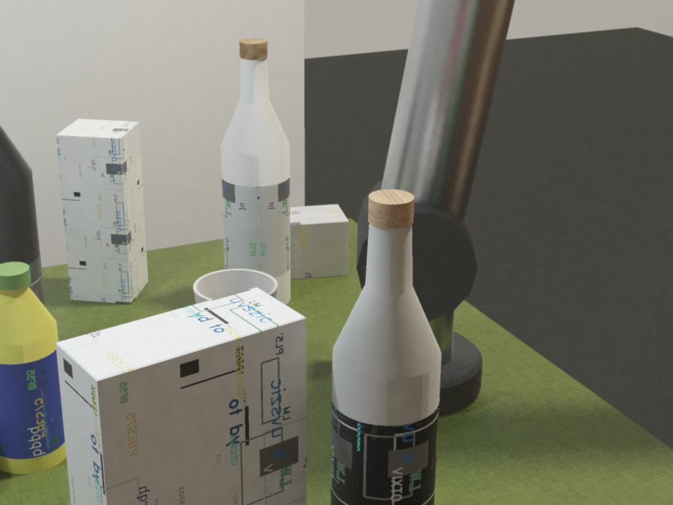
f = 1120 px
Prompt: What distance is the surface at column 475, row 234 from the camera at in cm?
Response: 366.3 cm

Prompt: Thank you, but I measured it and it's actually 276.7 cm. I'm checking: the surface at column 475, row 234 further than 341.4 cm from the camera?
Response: nope

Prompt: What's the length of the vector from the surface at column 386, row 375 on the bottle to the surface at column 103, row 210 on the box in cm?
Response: 45.1 cm

